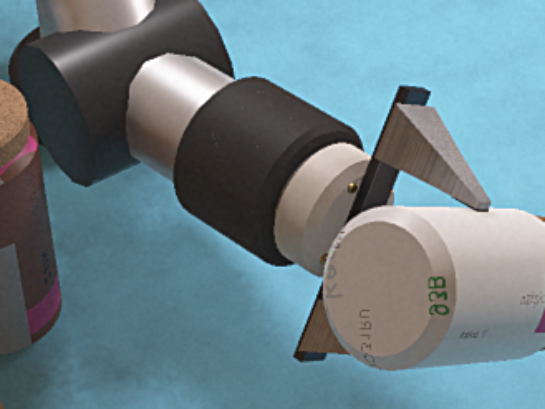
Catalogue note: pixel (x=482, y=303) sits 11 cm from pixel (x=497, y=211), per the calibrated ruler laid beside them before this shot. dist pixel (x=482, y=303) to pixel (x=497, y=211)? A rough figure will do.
11 cm
